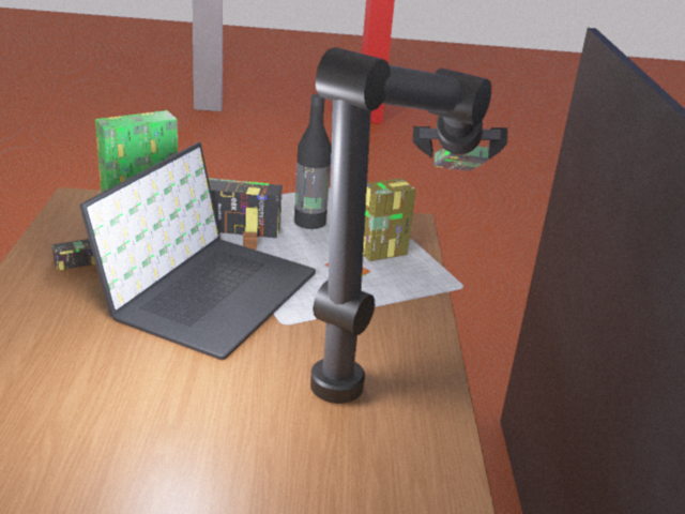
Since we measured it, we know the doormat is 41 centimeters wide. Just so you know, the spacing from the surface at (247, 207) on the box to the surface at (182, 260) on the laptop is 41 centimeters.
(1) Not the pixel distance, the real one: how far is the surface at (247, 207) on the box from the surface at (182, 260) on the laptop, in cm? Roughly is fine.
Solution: 41 centimeters
